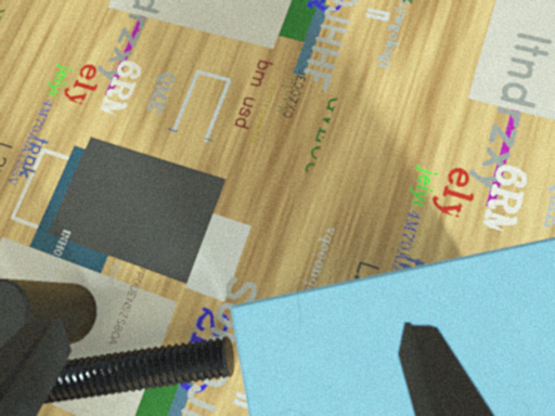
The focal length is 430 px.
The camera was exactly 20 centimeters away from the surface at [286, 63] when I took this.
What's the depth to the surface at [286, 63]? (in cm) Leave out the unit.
20
